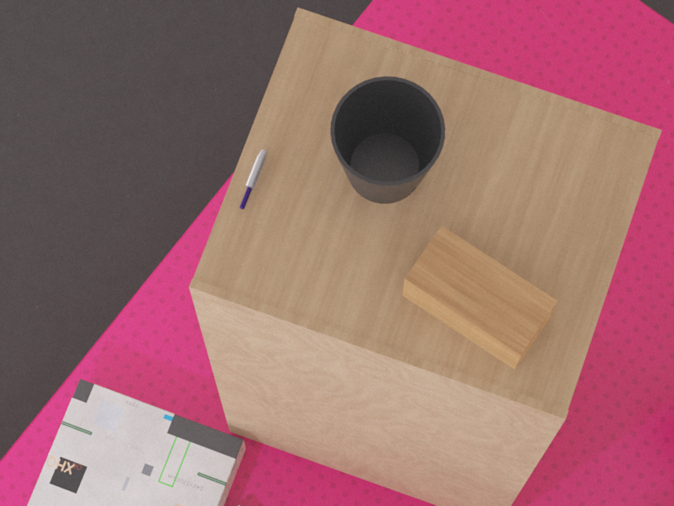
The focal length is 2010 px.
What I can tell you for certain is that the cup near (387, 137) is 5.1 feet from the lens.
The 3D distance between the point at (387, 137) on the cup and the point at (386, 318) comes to 0.5 feet.
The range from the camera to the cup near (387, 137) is 5.1 feet.
